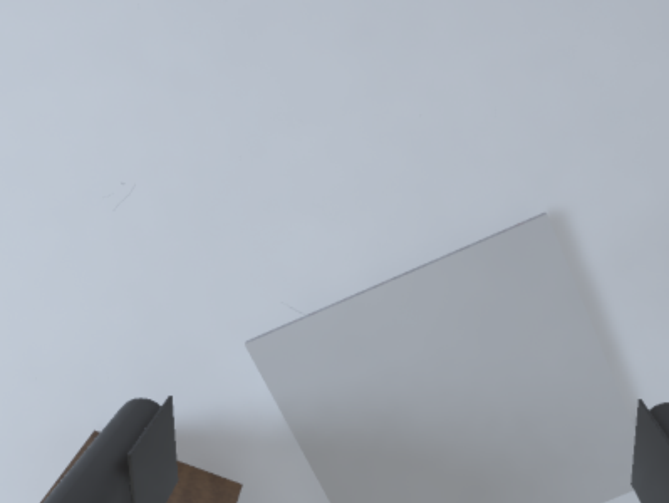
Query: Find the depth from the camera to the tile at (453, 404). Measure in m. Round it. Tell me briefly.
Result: Approximately 0.23 m.
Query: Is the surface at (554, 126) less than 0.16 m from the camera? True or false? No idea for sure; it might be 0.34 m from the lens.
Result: False
